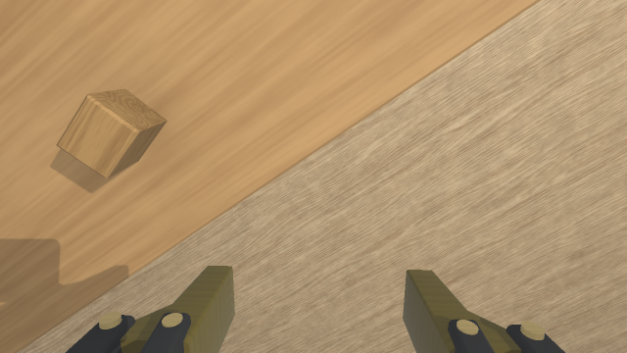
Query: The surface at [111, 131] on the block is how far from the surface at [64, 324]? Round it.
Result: 171 centimeters.
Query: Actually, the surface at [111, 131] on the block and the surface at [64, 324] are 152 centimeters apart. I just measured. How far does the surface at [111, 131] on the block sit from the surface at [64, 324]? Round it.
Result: 152 centimeters.
